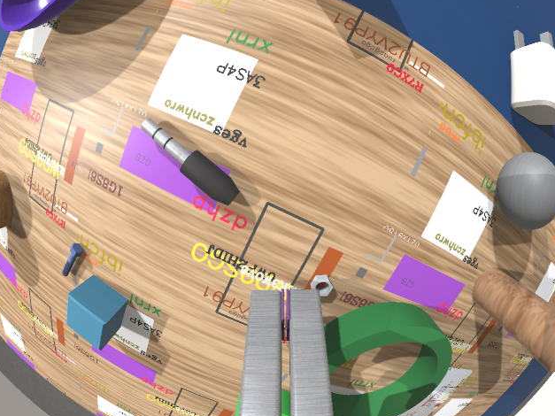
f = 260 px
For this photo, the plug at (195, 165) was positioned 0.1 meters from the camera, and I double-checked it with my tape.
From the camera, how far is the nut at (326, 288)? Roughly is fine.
About 0.12 meters.

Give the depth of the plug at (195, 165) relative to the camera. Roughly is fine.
0.1 meters.

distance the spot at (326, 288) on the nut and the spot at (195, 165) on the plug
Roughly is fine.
About 0.08 meters.

